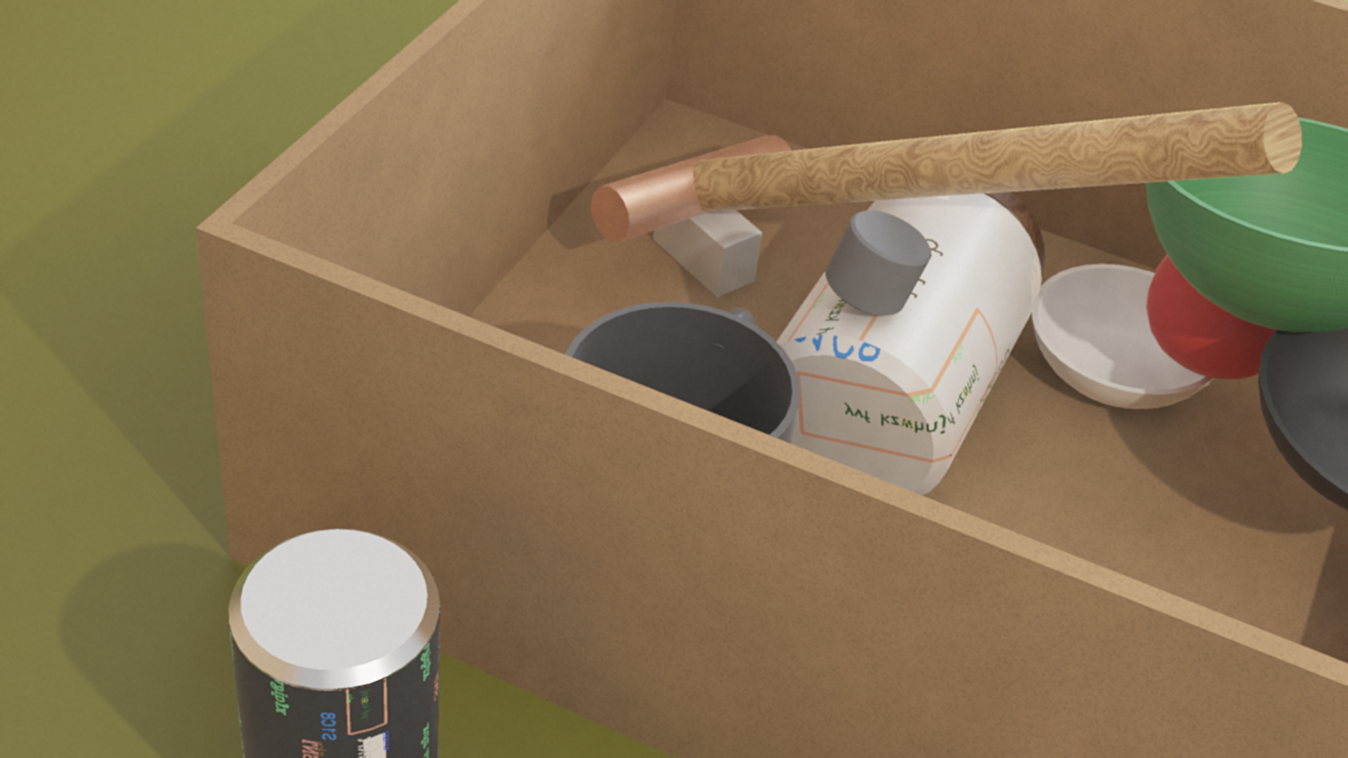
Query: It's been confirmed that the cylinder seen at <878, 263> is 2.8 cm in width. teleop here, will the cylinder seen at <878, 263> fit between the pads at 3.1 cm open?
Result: Yes.
